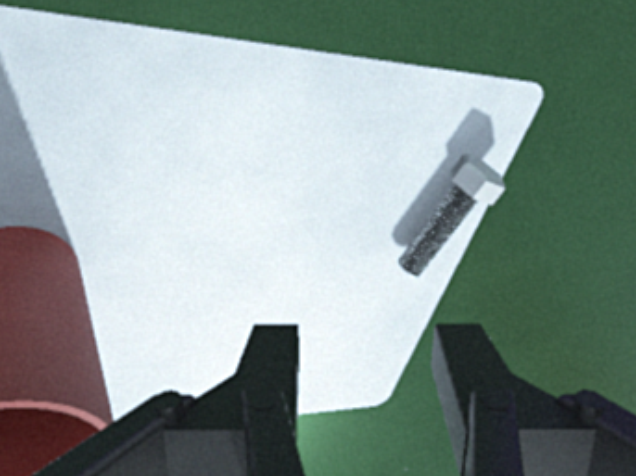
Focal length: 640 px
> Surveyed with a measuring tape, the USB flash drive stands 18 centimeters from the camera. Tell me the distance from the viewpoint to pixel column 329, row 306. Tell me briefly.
The depth is 38 centimeters.
